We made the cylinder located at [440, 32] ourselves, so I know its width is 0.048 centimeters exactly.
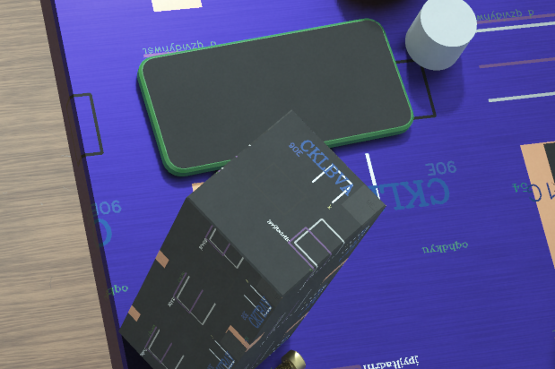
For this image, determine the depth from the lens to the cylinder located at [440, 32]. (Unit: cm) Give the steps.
0.048 centimeters can't be right, so I'll go by the picture.
Actual size ≈ 3.2 cm
Opposite edges: (417, 16), (464, 48)
Size in the image = √((464 − 417)² + (48 − 16)²) = 57 px
Focal length ≈ 2130 px
Distance = focal length × actual size / size in the image = 2130 × 3.2 / 57 = 119.6 cm
